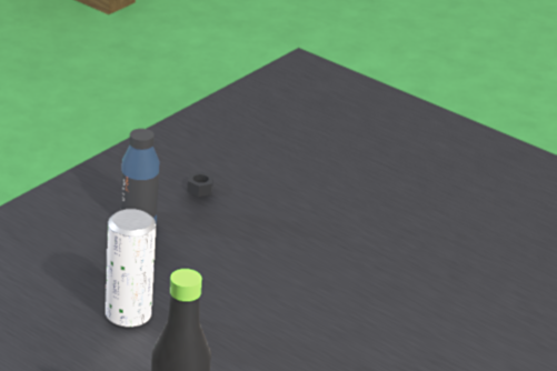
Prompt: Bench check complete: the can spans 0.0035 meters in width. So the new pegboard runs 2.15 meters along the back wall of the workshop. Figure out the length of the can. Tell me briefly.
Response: 0.14 meters end to end.

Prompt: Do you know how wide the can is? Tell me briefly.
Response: 0.0035 meters can't be right. It looks like about 0.05 meters.

